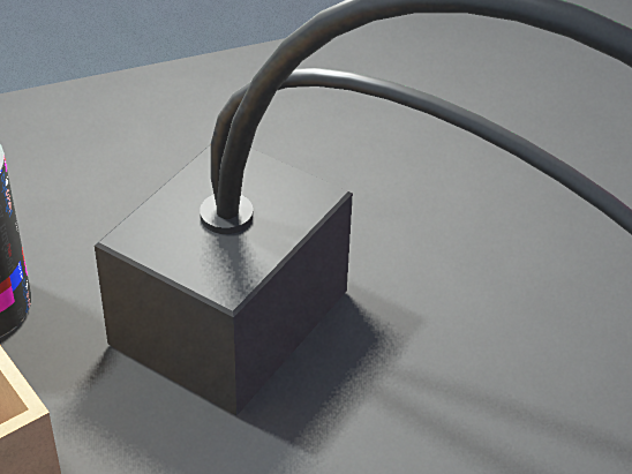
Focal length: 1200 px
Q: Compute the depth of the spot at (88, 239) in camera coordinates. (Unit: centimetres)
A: About 78.4 centimeters from the camera.
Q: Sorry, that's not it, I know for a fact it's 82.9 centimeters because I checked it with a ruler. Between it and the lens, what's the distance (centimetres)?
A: 82.9 centimeters, as you mentioned.
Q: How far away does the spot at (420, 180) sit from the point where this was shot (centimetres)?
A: The depth is 88.3 centimeters.
